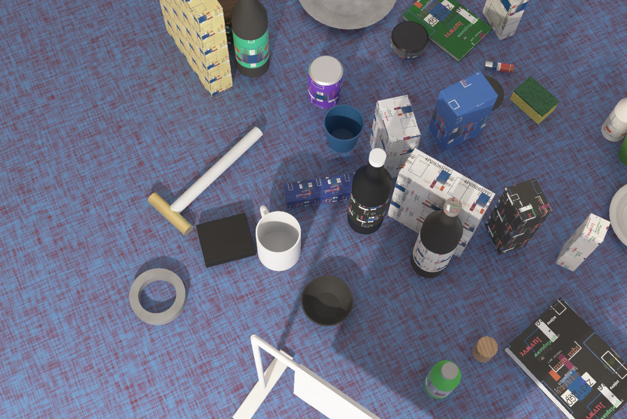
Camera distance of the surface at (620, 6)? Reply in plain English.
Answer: Around 6.6 feet.
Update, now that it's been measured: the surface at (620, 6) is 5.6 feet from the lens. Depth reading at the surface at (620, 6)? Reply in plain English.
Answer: Depth: 5.6 feet.
